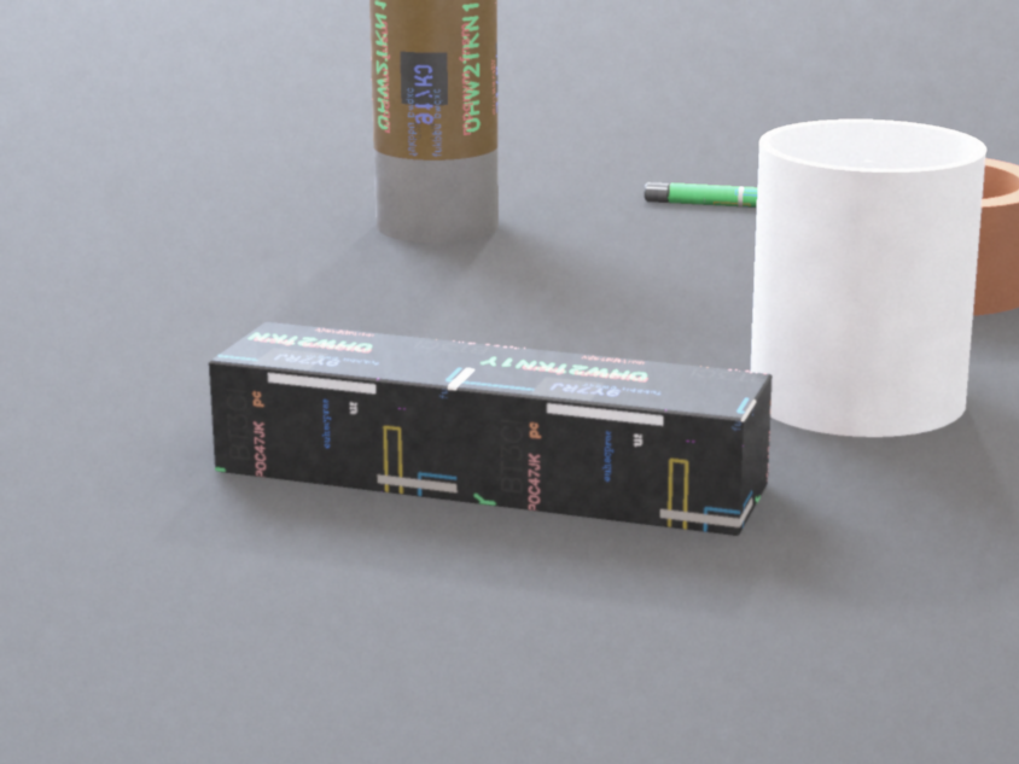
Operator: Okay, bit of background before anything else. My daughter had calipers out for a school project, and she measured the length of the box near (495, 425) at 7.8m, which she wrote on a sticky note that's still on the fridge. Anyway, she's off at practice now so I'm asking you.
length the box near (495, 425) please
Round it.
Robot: I think there's been a mix-up: it looks like 0.19m, not 7.8m.
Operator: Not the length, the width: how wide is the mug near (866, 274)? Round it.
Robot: Somewhere near 0.08m.
